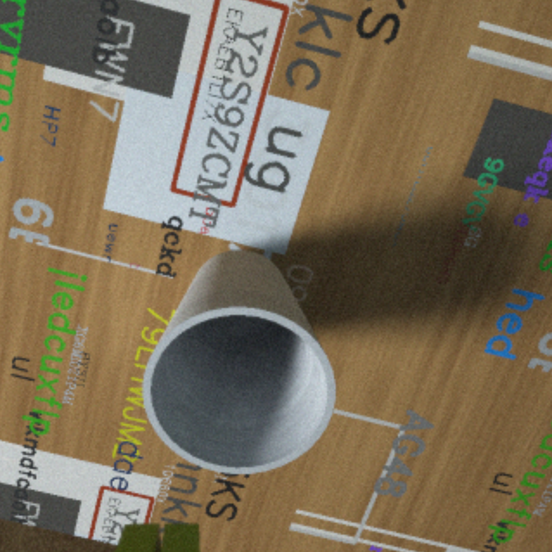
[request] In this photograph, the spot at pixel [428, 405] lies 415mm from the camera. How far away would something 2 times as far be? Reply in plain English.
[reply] That would be 830mm.
